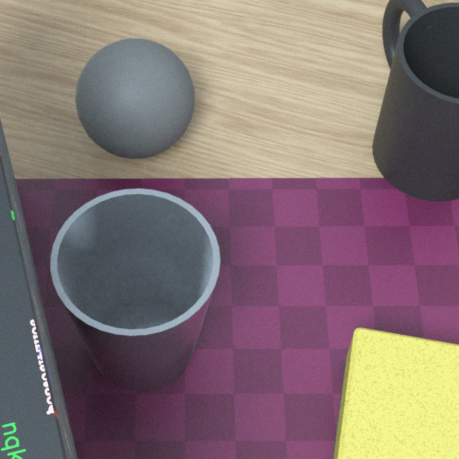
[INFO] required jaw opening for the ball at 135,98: 6.5 cm
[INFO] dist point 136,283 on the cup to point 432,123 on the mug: 17.1 cm
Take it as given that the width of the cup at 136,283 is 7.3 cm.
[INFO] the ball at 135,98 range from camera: 55.5 cm
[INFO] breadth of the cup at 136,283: 7.3 cm
